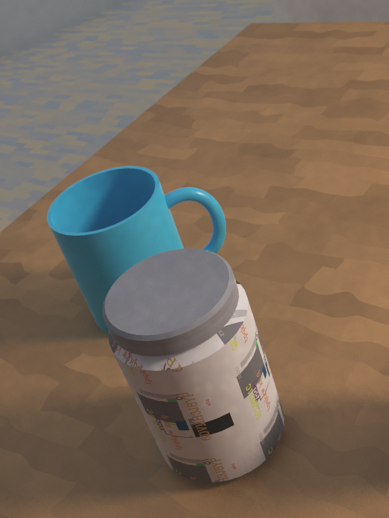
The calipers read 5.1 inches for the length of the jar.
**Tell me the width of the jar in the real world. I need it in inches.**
The width across the jar works out to 2.9 inches.

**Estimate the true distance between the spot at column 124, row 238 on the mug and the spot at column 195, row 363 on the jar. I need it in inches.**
From the spot at column 124, row 238 on the mug to the spot at column 195, row 363 on the jar it is 6 inches.

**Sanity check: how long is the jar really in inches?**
Along its longest axis, the jar measures 5.1 inches.

